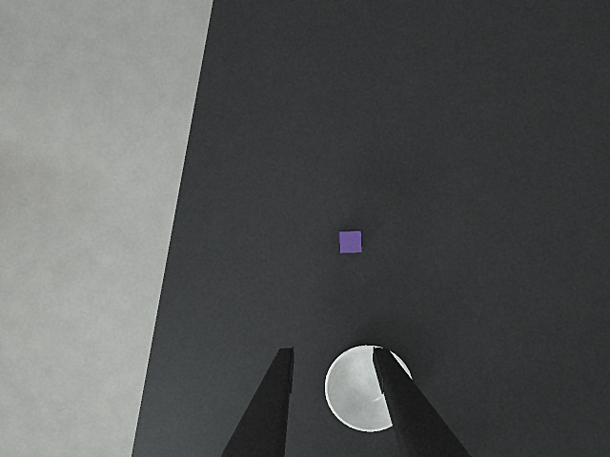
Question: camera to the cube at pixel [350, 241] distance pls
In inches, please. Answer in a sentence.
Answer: Measured from the camera, the cube at pixel [350, 241] is 16.7 inches away.

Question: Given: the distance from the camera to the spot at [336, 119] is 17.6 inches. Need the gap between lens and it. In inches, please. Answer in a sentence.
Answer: The depth of the spot at [336, 119] is 17.6 inches.

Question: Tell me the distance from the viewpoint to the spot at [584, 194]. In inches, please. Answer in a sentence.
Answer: The spot at [584, 194] is at a depth of 17 inches.

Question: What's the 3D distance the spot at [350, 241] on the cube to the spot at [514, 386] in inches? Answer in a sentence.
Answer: A straight line from the spot at [350, 241] on the cube to the spot at [514, 386] would be 11.8 inches long.

